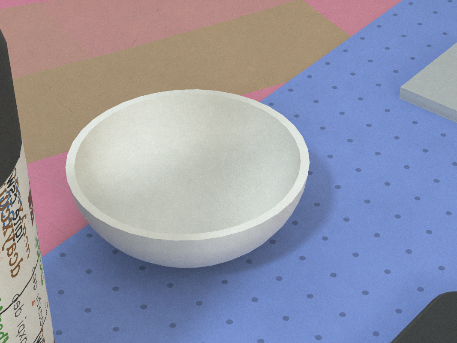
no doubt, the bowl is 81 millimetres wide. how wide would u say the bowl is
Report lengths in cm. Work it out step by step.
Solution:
Actual size = 8.1 cm (as stated)
There's nothing to calculate: the width is 8.1 cm.
